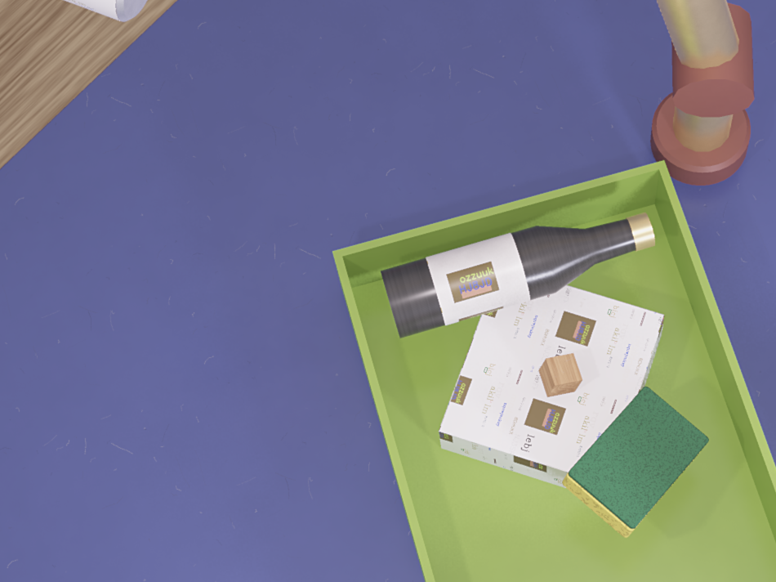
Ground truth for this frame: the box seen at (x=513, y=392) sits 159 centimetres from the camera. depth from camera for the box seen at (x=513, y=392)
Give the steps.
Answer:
Distance from the camera = 159.0 cm, as given
So the depth is 159.0 cm.
